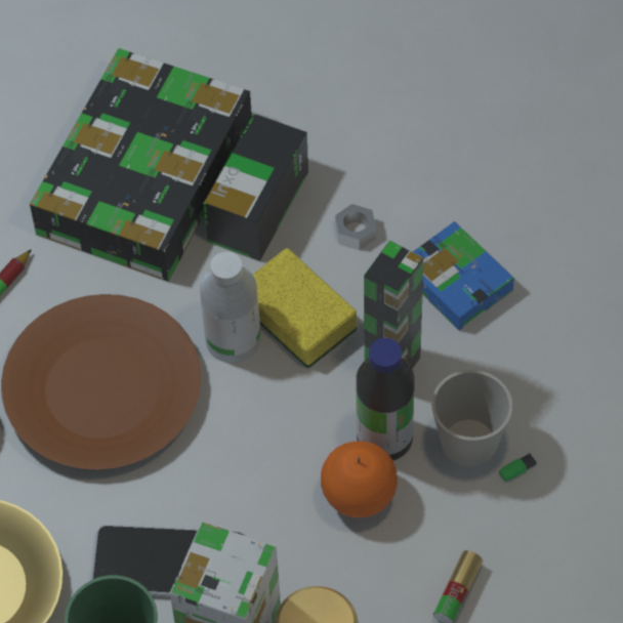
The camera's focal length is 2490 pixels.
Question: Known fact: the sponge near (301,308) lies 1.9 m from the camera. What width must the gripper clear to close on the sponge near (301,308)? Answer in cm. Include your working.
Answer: Depth = 190.0 cm (your figure)
Edge pixels: (272, 335), (324, 280)
Apparent size = sqrt((324 - 272)**2 + (335 - 280)**2) = 76 px
Actual size = depth * apparent size / focal length = 190.0 * 76 / 2490 = 5.8 cm
